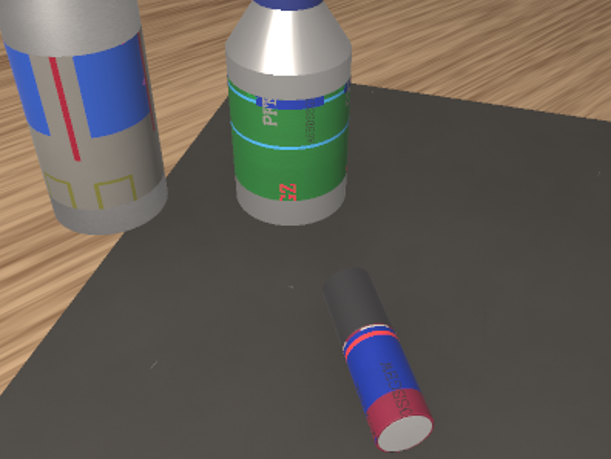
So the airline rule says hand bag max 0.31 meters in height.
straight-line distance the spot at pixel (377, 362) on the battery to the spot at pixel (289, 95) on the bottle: 0.113 meters
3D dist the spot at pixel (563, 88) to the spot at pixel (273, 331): 0.274 meters
